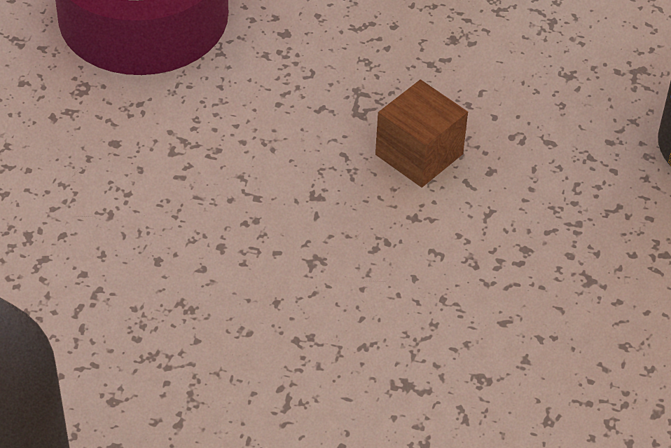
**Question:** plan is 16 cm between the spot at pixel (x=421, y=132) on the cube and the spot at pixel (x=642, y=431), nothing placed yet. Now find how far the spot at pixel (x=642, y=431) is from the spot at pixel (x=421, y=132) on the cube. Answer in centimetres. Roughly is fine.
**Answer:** 22 cm

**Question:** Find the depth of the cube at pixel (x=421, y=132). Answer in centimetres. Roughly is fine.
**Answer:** 108 cm

